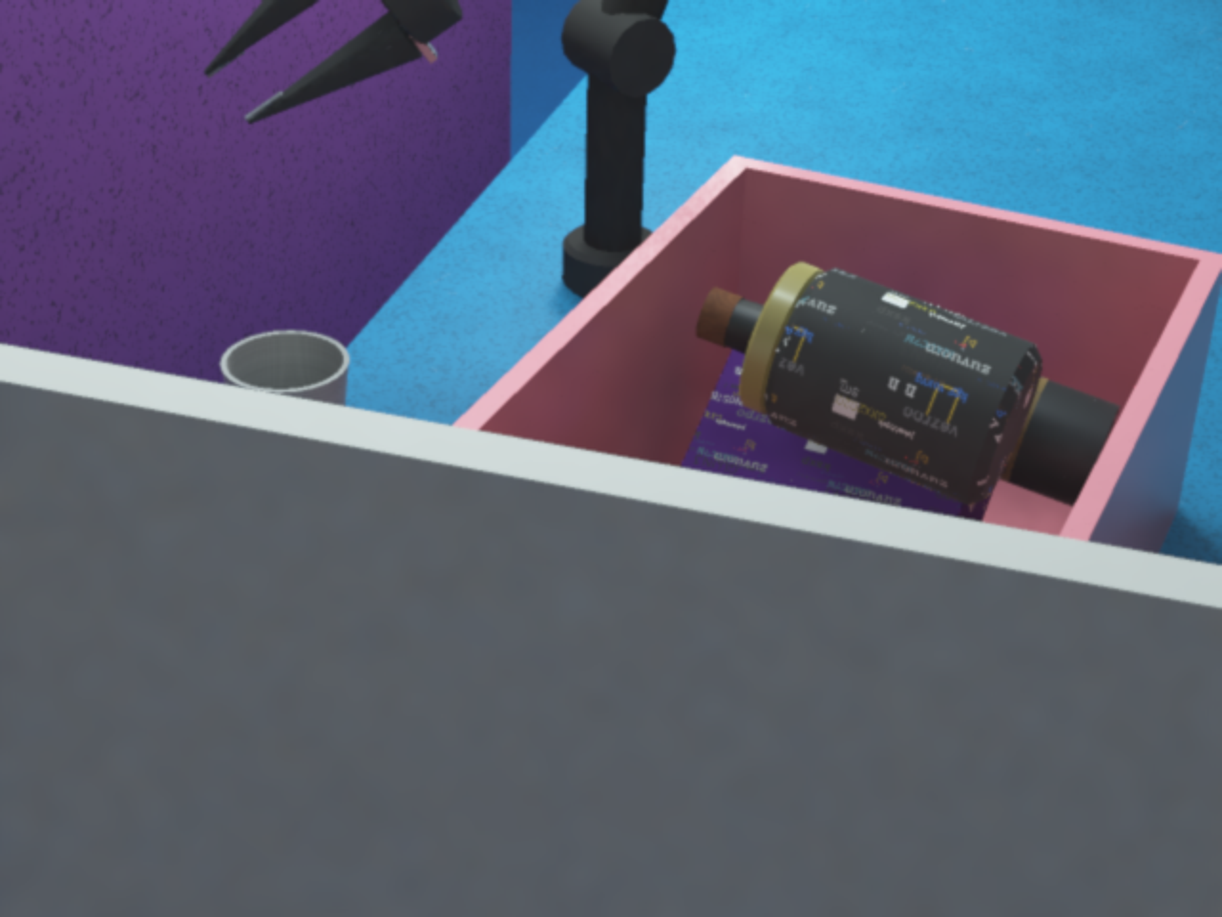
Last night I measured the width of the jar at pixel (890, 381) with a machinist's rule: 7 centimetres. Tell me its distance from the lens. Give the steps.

Physical size ~ 7.0 cm (given)
Edge pixels: (855, 460), (919, 300)
Size in pixels = sqrt((919 - 855)**2 + (460 - 300)**2) = 172 px
Focal length ~ 2150 px
Distance from the camera = focal length * physical size / size in pixels = 2150 * 7.0 / 172 = 87.5 cm
